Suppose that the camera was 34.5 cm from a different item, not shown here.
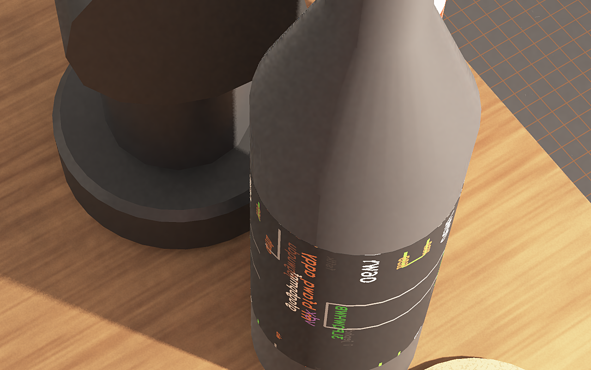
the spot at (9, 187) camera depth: 61.8 cm
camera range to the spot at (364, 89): 38.1 cm
